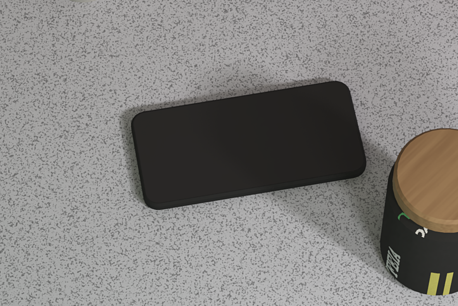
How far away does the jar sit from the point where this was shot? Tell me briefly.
Depth: 116.8 centimetres.
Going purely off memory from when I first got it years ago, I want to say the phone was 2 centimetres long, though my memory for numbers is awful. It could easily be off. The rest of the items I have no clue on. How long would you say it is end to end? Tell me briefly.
I make the phone about 14.7 centimetres.
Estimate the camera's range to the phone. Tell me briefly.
It's 130 centimetres away.
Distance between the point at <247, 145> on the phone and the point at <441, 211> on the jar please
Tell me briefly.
Roughly 17.8 centimetres.
